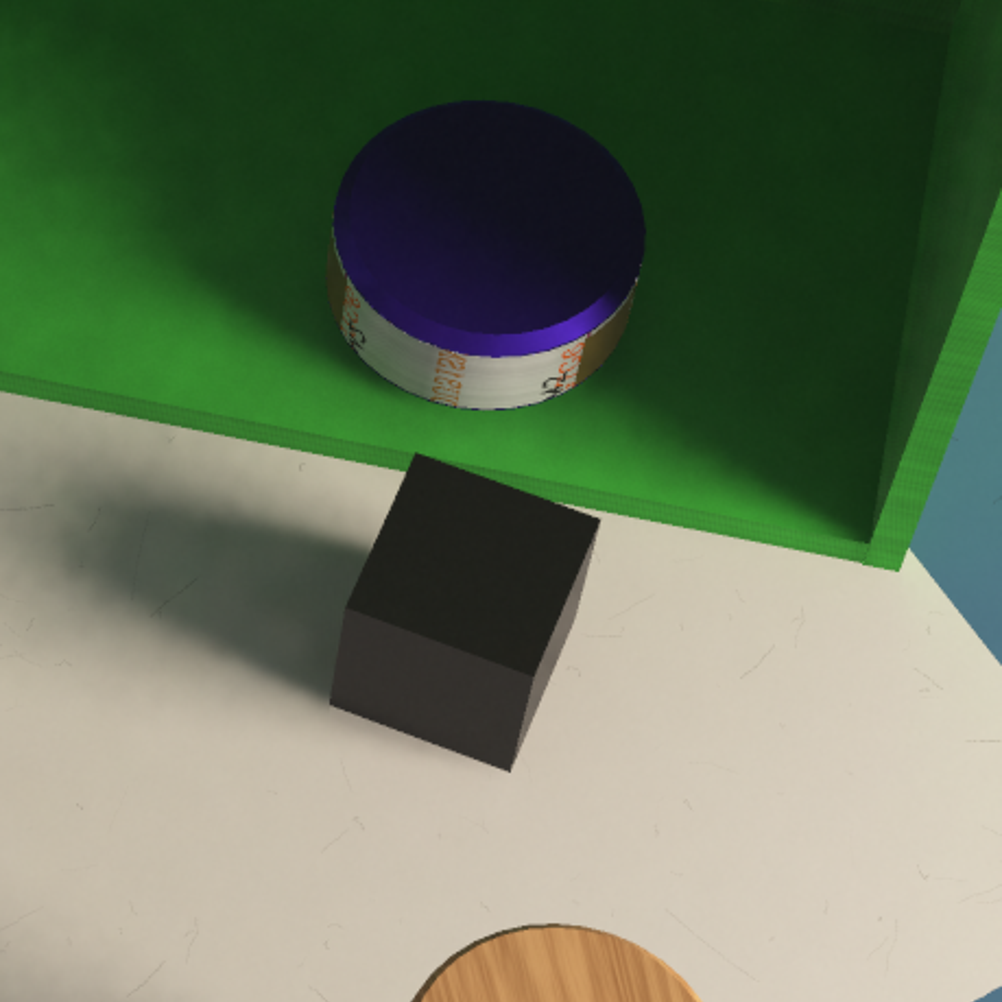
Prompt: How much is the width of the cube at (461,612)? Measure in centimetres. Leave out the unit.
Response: 5.6

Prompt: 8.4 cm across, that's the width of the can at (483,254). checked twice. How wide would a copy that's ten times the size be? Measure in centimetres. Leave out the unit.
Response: 84

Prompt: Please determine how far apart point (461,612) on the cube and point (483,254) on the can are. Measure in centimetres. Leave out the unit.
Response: 11.7

